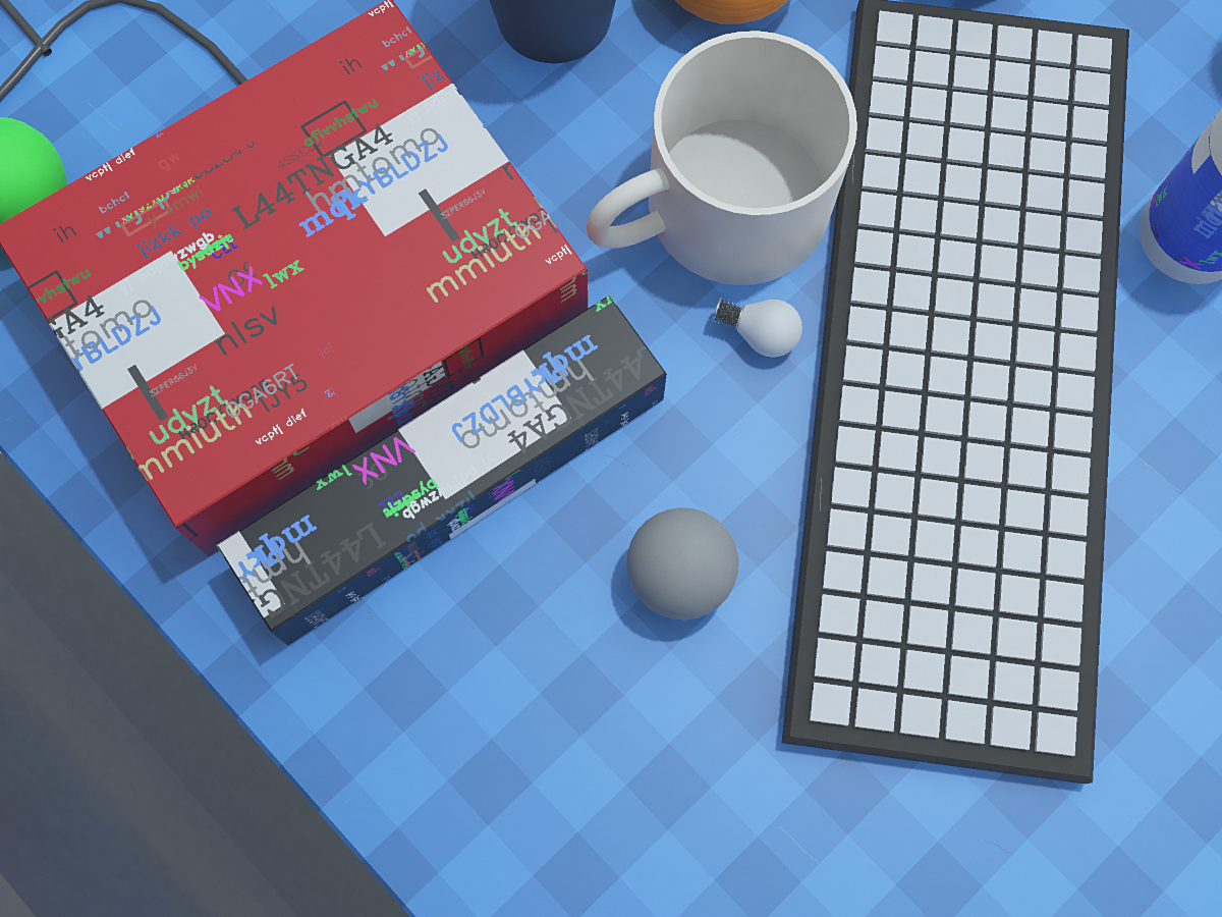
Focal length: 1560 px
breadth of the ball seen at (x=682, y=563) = 4.6 cm
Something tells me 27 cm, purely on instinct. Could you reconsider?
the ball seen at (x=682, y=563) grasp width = 4.6 cm
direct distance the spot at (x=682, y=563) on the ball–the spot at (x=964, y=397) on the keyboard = 15.7 cm
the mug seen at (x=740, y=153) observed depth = 73.7 cm
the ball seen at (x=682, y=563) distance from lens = 64 cm
